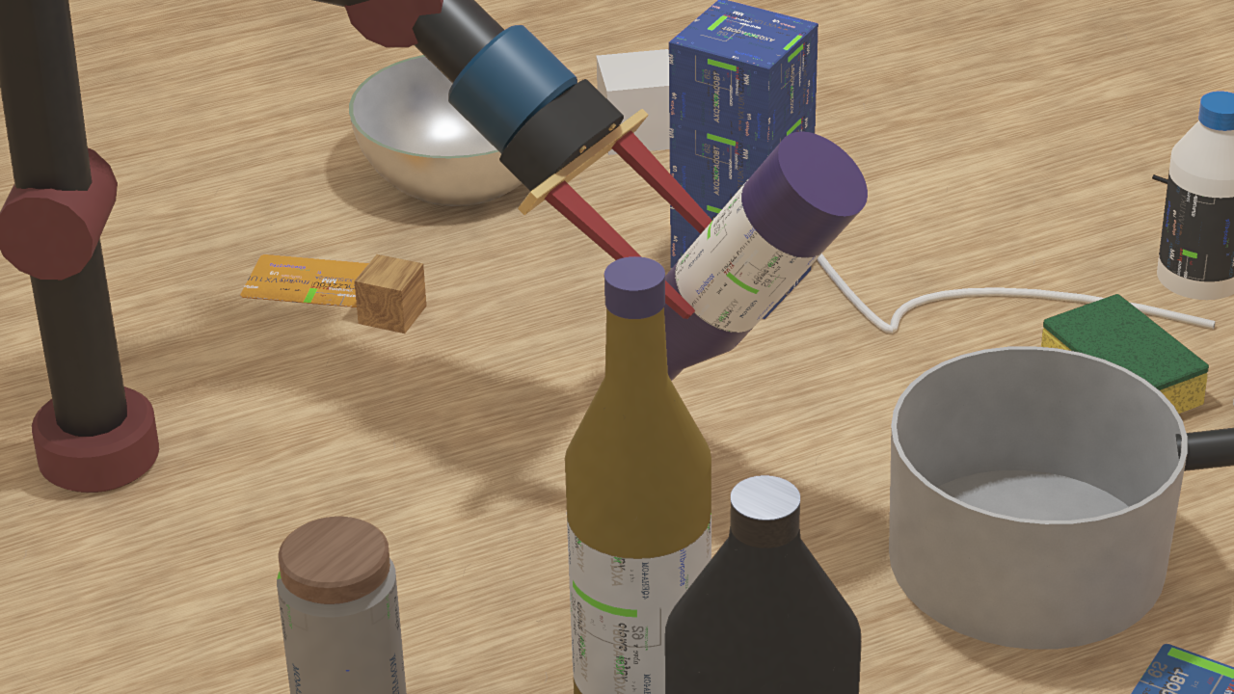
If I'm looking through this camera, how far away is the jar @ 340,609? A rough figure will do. The camera is 4 ft from the jar @ 340,609.
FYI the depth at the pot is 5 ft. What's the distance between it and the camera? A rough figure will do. That's given as 5 ft.
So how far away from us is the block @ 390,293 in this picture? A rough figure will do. 5 ft.
